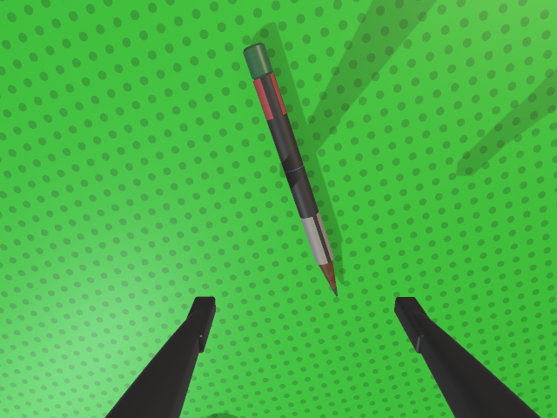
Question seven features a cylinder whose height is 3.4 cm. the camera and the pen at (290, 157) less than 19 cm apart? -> yes
